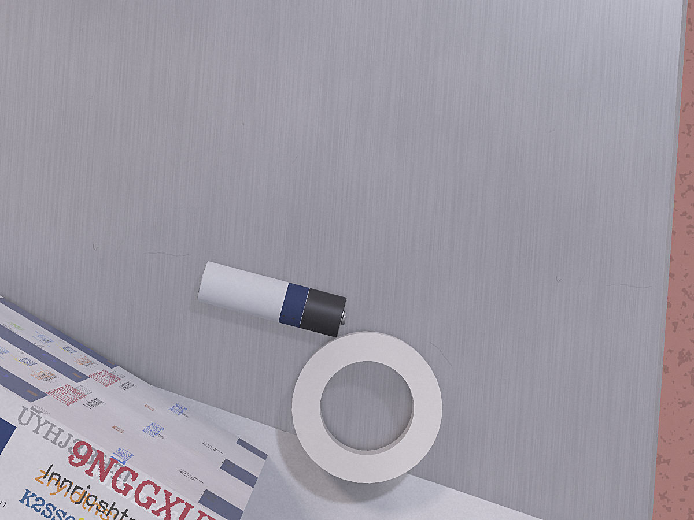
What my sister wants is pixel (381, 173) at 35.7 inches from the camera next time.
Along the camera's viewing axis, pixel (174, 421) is 27.6 inches out.
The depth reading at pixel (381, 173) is 30.4 inches.
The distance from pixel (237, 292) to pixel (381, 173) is 2.6 inches.
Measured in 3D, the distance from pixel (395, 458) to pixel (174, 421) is 3.5 inches.
